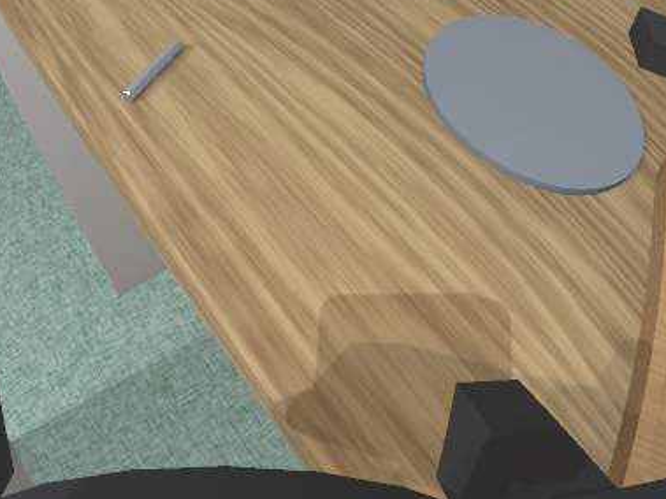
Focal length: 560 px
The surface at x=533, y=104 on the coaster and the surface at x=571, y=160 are 29 mm apart.
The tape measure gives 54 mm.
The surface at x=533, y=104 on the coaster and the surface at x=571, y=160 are 54 mm apart.
